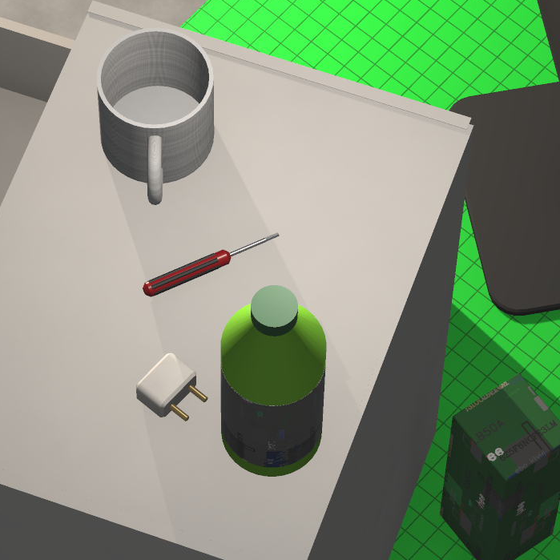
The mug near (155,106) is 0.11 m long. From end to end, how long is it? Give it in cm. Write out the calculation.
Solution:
Physical size ≈ 11.0 cm, as given
So the length is 11.0 cm.
